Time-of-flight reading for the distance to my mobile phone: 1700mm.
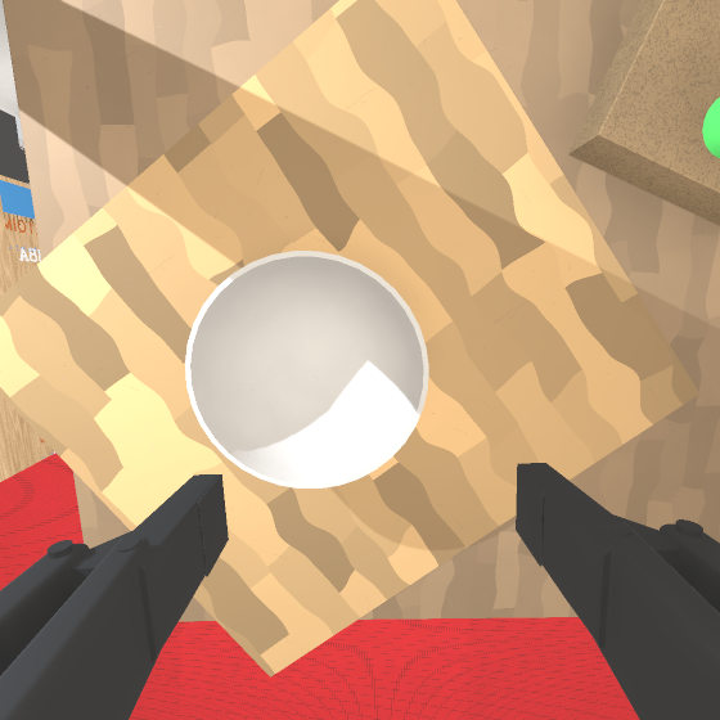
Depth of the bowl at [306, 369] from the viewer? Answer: 272mm
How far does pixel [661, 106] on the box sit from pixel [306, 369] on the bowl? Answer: 263mm
